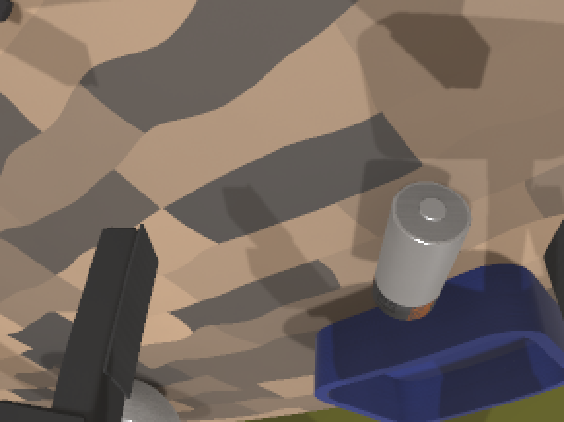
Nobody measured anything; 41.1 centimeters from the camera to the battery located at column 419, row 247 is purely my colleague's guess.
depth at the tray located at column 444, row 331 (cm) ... 19
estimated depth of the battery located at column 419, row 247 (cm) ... 14.3
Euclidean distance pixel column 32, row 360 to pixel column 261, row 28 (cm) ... 33.8
